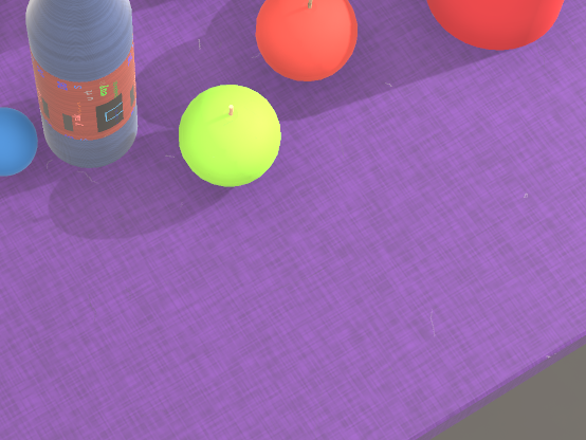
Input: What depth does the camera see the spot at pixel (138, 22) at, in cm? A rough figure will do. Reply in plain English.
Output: That's 112cm.
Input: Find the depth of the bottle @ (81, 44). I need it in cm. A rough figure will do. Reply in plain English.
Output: It's about 95cm away.
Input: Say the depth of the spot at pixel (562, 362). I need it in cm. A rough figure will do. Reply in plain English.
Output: Roughly 192cm from the viewpoint.
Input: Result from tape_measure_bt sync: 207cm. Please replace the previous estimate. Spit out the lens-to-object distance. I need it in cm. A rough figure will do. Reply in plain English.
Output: 207cm.
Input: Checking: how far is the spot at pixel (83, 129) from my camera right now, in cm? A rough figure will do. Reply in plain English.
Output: The camera is 111cm from the spot at pixel (83, 129).
